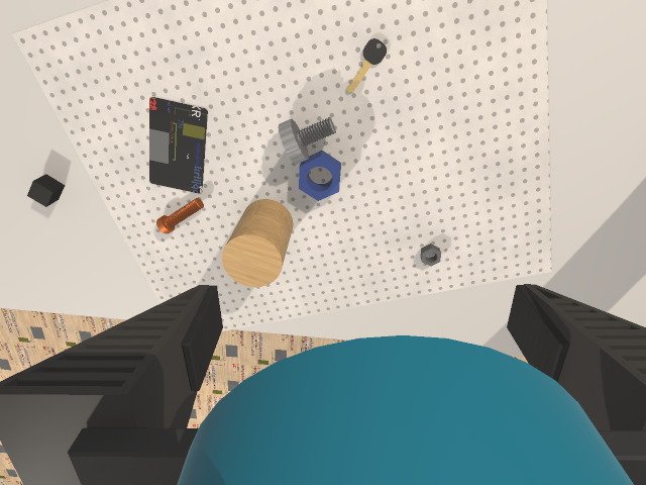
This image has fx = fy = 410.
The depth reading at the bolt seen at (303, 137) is 366 mm.
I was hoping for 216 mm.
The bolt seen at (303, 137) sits 366 mm from the camera.
